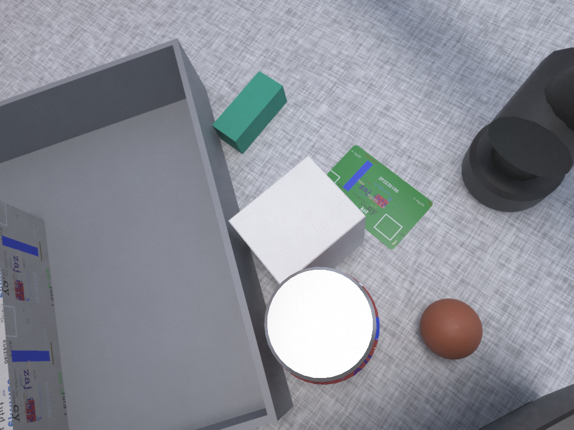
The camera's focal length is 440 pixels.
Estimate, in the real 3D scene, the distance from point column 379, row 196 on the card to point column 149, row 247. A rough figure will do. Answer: Around 21 cm.
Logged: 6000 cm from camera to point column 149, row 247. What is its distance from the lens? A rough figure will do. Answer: That 6000 cm doesn't fit this picture. I'd estimate 39 cm.
